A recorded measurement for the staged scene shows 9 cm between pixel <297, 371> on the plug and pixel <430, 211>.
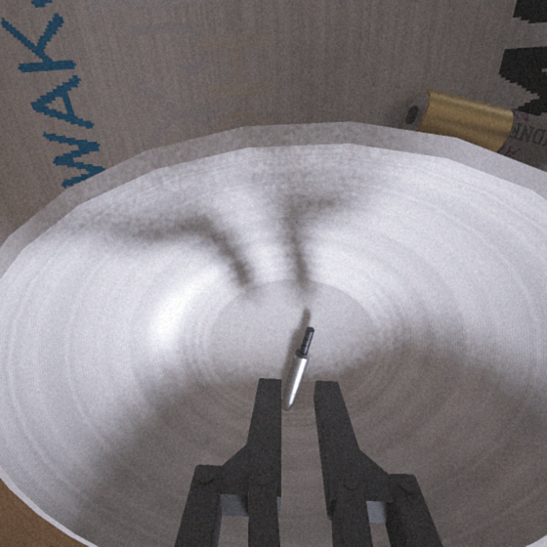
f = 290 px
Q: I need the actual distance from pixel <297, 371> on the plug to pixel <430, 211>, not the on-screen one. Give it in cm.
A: 9cm
